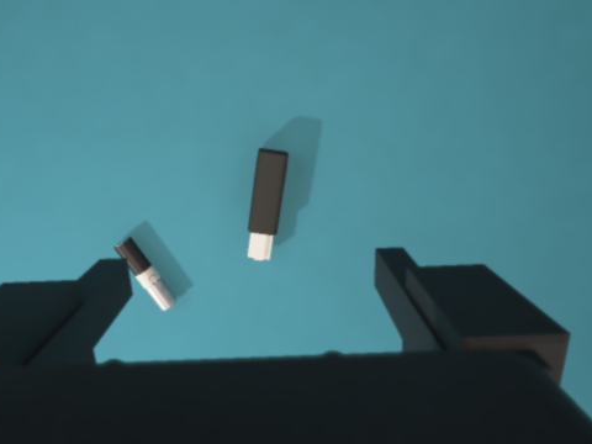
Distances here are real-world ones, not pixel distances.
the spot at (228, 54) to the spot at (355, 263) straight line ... 12.8 centimeters
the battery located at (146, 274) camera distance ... 21 centimeters
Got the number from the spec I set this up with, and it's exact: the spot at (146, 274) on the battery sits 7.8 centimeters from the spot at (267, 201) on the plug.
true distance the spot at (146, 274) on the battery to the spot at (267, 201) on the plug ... 7.8 centimeters
